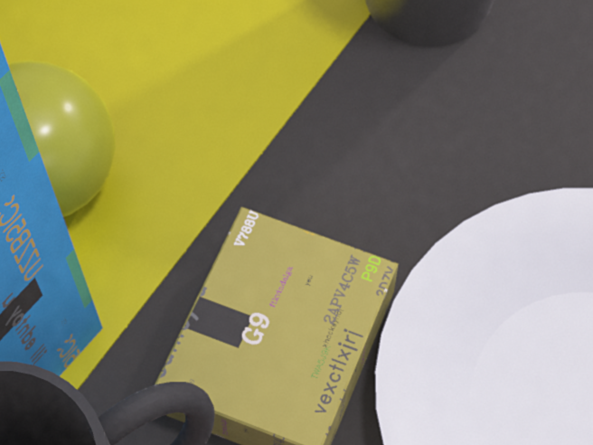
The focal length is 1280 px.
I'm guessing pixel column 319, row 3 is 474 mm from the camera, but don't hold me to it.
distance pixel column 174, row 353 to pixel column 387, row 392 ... 80 mm
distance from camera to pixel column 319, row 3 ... 584 mm
